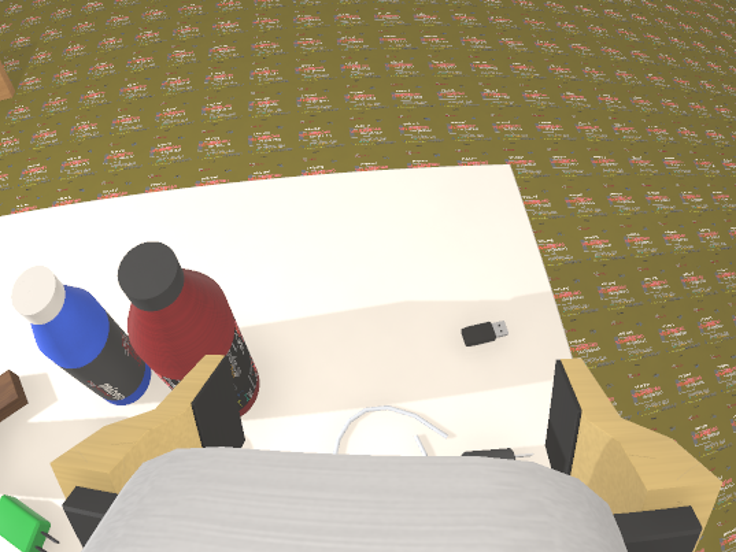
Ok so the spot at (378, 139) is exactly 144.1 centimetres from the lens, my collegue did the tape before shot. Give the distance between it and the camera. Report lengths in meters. 1.441 m
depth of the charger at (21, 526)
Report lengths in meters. About 0.263 m
